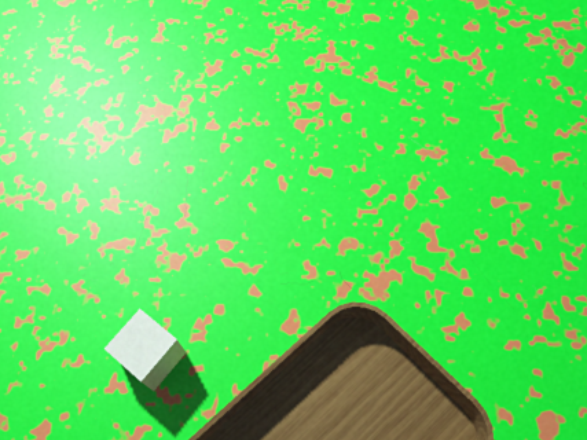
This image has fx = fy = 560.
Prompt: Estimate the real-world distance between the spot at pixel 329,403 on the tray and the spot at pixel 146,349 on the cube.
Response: As the crow flies, the spot at pixel 329,403 on the tray to the spot at pixel 146,349 on the cube is 0.095 meters.

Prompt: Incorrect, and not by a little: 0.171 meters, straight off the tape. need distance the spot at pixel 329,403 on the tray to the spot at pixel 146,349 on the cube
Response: Straight-line distance, the spot at pixel 329,403 on the tray to the spot at pixel 146,349 on the cube: 0.171 meters.

